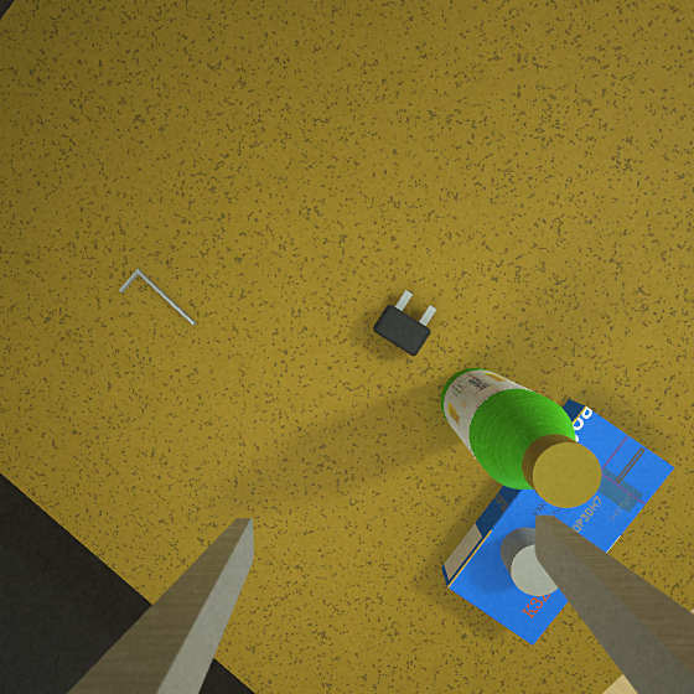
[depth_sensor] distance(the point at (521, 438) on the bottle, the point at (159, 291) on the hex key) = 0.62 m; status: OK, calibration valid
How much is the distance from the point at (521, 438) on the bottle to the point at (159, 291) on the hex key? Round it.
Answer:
0.62 m
